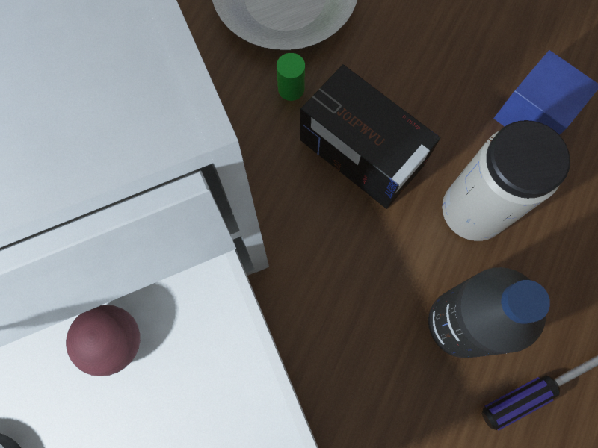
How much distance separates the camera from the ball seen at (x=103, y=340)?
471 millimetres
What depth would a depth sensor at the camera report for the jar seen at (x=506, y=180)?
437 millimetres
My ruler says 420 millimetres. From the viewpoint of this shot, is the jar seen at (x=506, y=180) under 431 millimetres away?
Yes
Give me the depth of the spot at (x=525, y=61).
610 millimetres
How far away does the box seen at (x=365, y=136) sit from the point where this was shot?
507 millimetres
